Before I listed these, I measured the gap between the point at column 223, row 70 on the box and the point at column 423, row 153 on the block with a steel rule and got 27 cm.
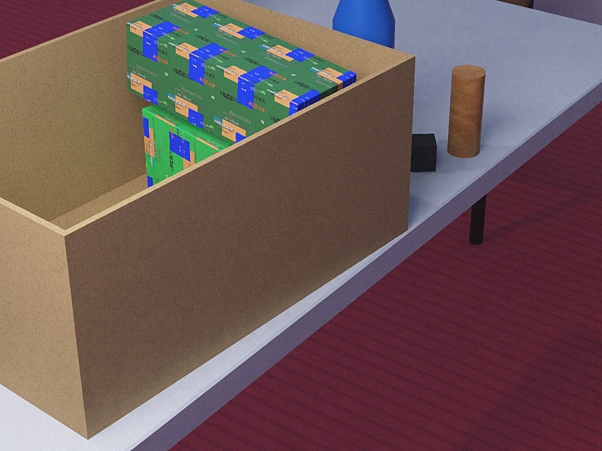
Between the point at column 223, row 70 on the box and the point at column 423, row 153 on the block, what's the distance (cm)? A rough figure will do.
27
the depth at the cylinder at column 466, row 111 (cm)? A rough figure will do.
127
